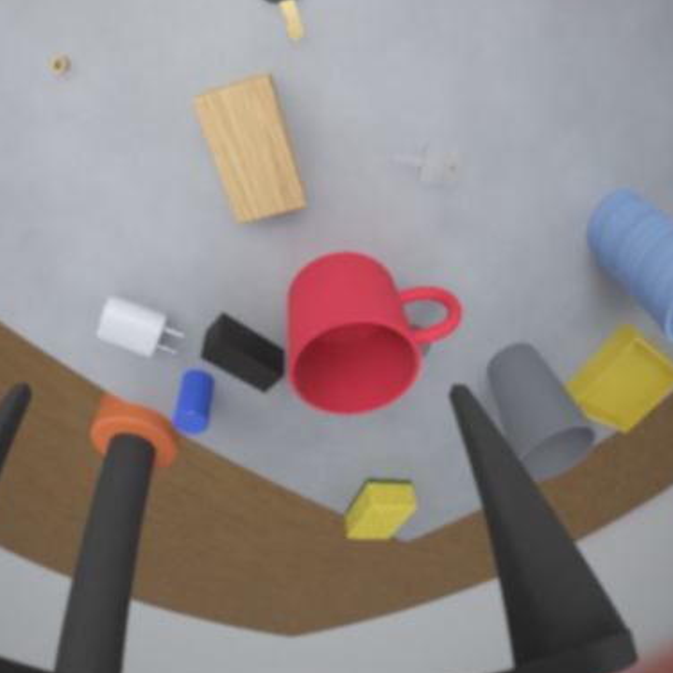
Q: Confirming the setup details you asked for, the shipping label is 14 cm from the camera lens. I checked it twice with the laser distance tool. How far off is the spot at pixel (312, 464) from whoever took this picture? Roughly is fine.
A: Along the camera's viewing axis, the spot at pixel (312, 464) is 46 cm out.
